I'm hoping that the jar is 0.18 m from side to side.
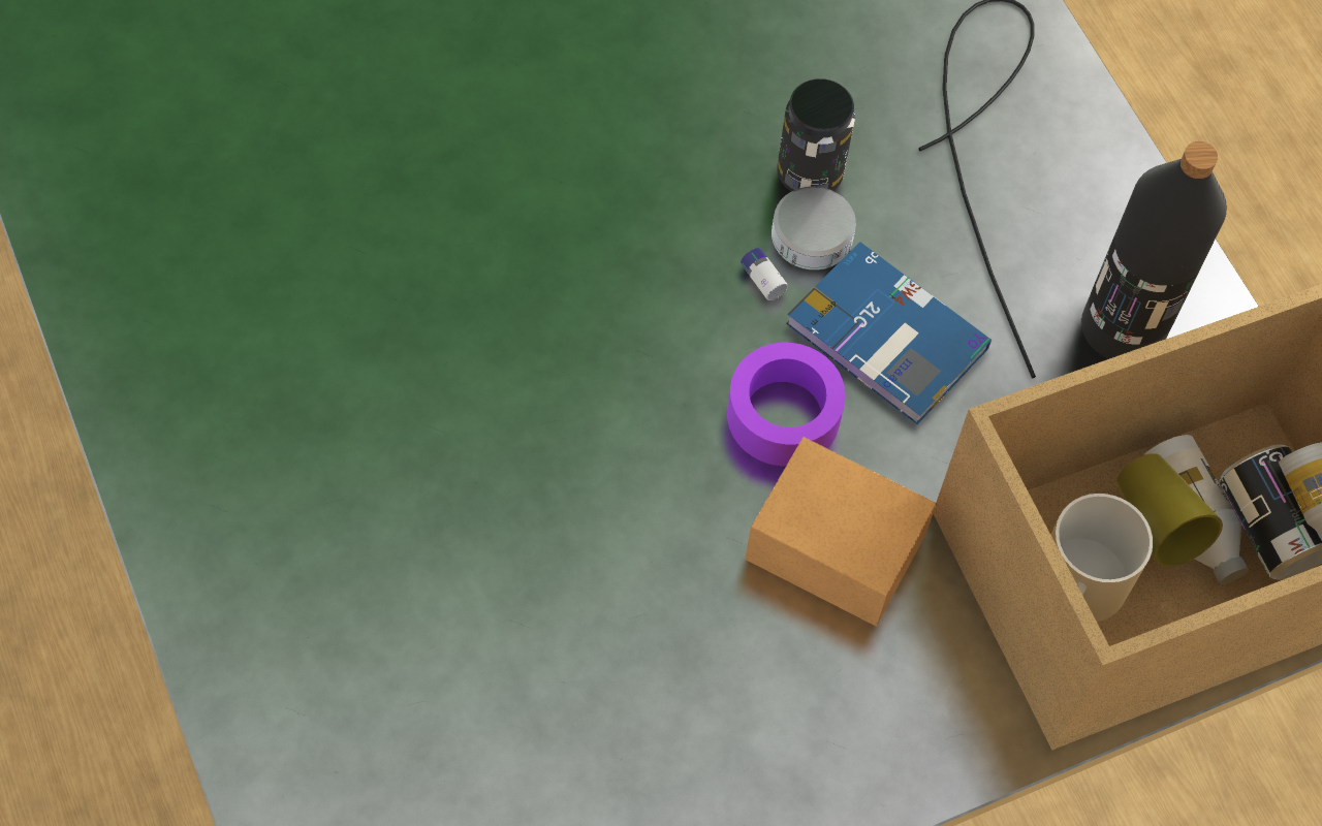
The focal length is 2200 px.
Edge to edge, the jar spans 0.07 m.
